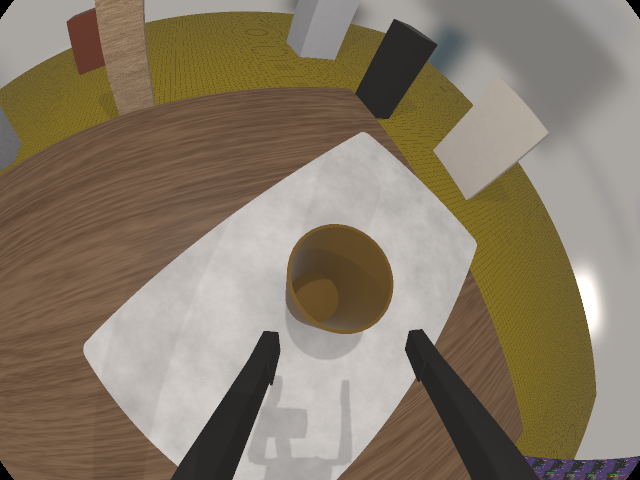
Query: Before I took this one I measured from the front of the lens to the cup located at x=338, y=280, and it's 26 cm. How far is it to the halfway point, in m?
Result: 0.13 meters
